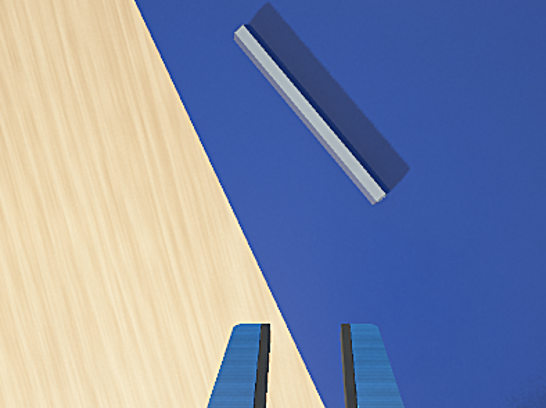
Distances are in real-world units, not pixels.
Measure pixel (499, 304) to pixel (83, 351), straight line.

I get 17 centimetres.

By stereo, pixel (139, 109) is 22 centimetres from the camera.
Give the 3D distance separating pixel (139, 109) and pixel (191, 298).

Straight line: 8 centimetres.

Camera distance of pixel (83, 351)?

23 centimetres from the camera.

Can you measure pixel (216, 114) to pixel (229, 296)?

I get 7 centimetres.

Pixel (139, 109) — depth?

You said it's 22 centimetres.

